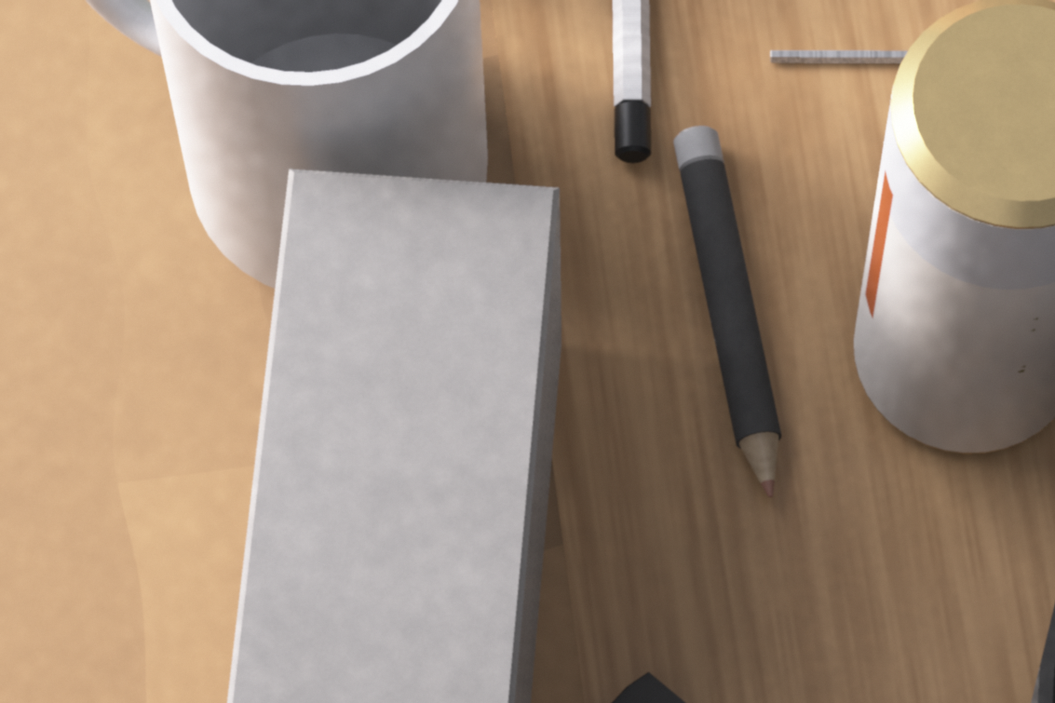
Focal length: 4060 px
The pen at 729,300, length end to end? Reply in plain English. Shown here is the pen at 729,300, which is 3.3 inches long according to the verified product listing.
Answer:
You said it's 3.3 inches.
